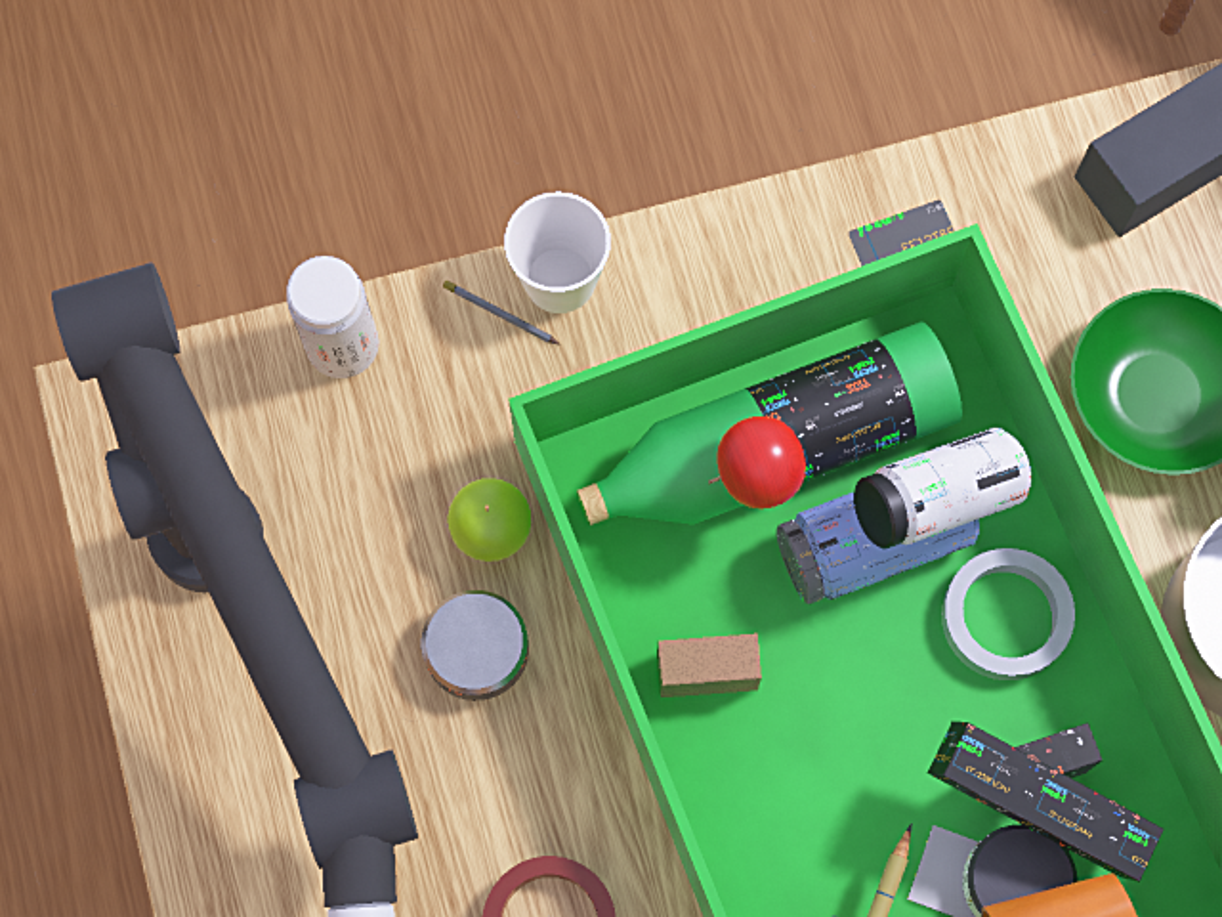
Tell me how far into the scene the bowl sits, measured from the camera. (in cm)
Around 196 centimeters.
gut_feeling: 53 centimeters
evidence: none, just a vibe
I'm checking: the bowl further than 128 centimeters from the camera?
Yep.
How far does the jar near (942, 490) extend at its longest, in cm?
Around 14 centimeters.
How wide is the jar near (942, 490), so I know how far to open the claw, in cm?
Around 6 centimeters.
